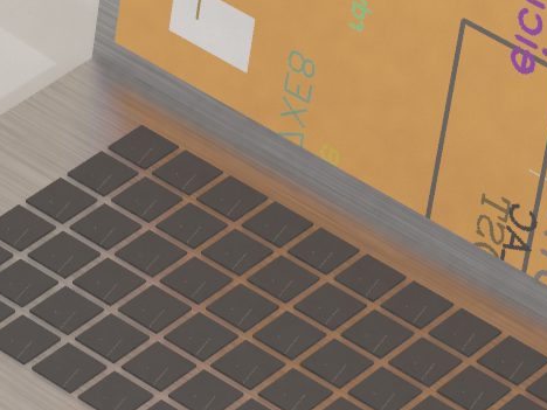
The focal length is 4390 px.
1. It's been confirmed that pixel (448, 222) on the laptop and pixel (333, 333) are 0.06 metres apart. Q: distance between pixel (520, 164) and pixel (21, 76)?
I get 0.21 metres.
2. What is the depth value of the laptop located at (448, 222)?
It's 1.46 metres away.
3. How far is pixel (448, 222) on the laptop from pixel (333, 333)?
The answer is 0.06 metres.
